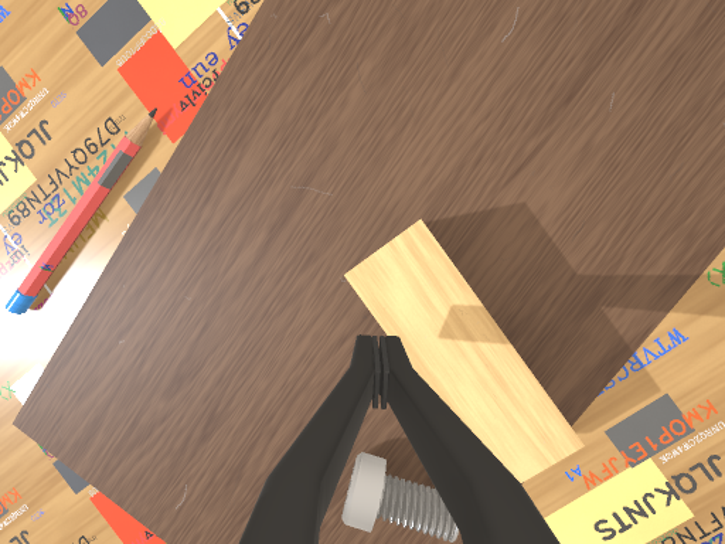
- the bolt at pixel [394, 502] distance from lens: 16.8 cm
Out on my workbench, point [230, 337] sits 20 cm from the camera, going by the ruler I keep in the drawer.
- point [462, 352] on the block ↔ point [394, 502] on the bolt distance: 8.5 cm
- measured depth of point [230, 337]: 20 cm
